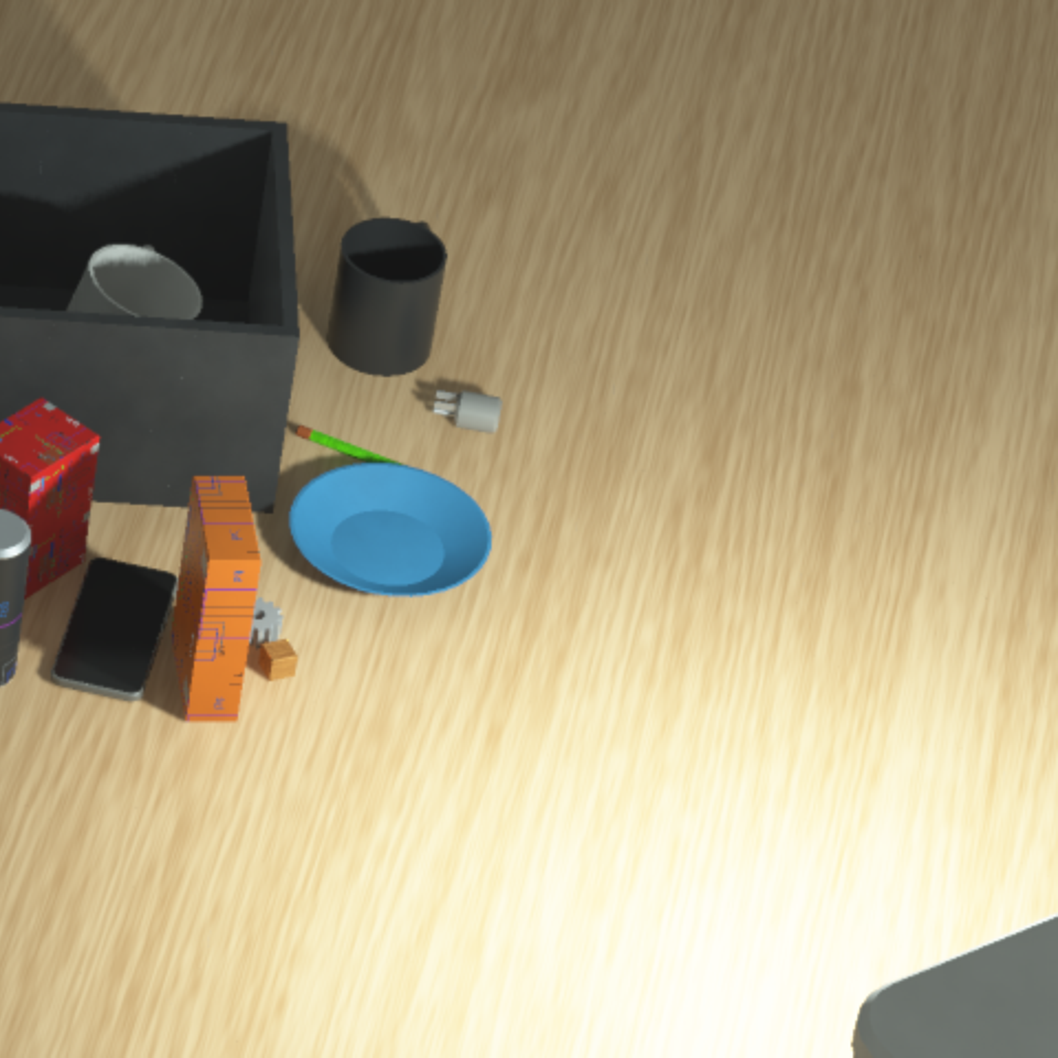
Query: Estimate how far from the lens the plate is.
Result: ~13.7 feet
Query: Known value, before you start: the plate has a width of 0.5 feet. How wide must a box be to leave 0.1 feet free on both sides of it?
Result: 0.7 feet
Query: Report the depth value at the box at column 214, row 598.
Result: ~13.2 feet
